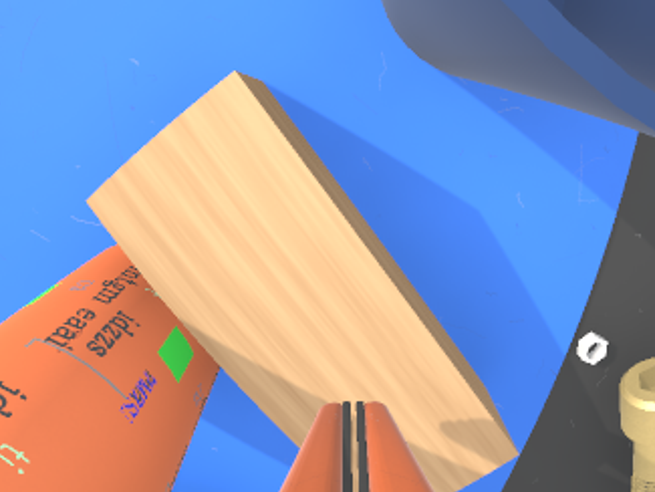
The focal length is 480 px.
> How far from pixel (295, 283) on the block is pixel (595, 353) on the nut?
117 millimeters.
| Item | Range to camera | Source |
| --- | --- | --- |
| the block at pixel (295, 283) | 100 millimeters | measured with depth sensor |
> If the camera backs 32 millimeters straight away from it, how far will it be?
132 millimeters.
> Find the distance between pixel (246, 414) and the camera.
152 millimeters.
